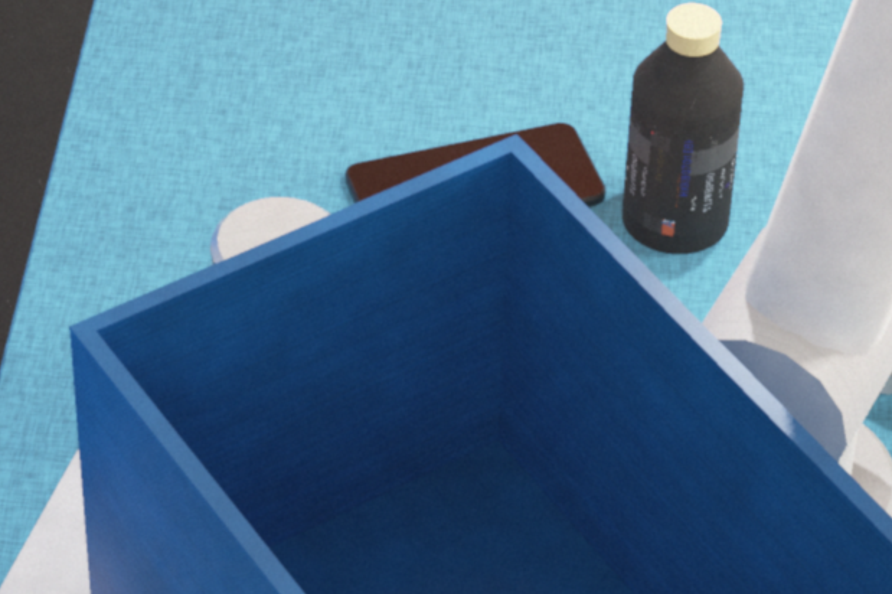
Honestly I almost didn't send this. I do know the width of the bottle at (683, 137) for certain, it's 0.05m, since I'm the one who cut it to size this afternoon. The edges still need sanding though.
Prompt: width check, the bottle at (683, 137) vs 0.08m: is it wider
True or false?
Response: false

